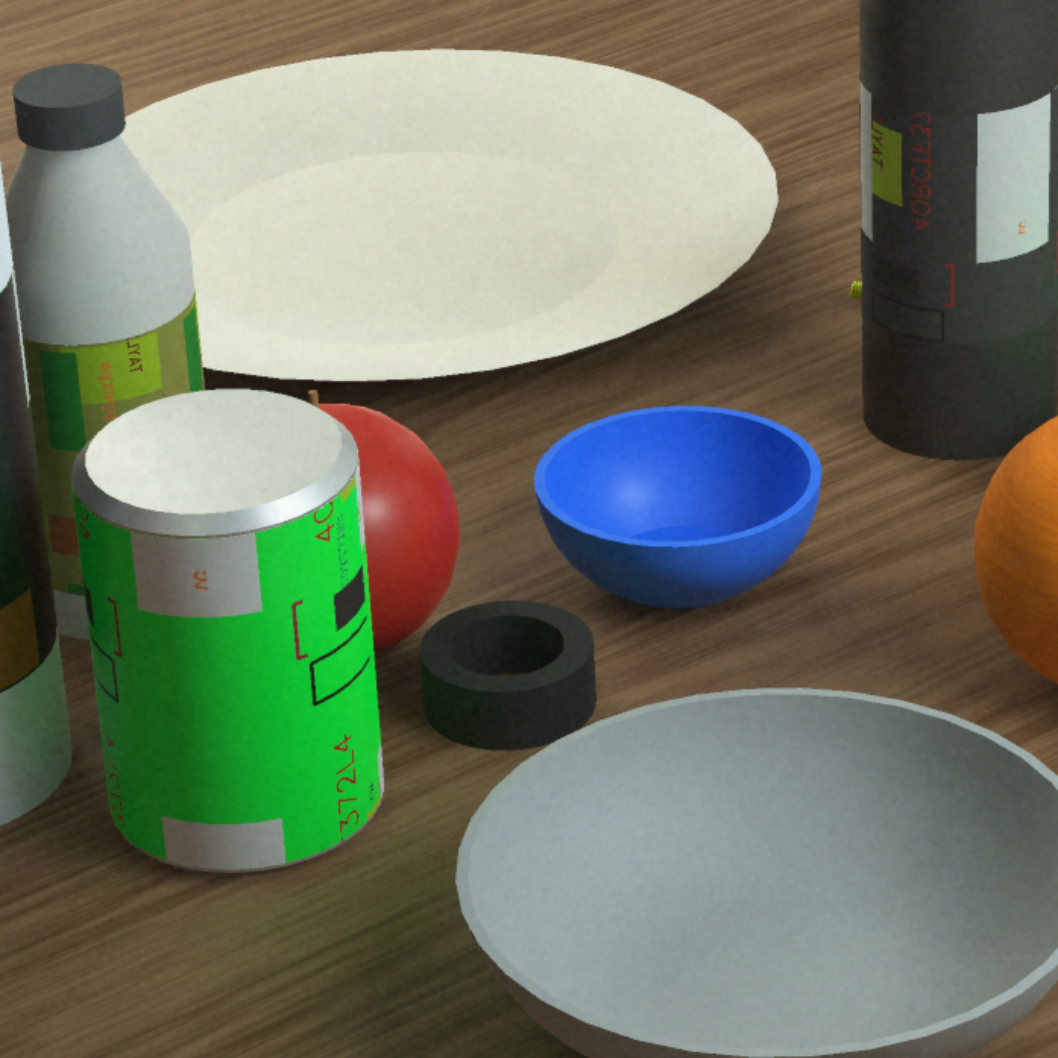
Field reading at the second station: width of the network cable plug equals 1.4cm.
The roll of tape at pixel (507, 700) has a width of 4.7cm.
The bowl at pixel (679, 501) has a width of 7.9cm.
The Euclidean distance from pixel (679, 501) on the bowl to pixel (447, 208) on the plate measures 23cm.
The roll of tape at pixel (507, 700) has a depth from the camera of 113.4cm.
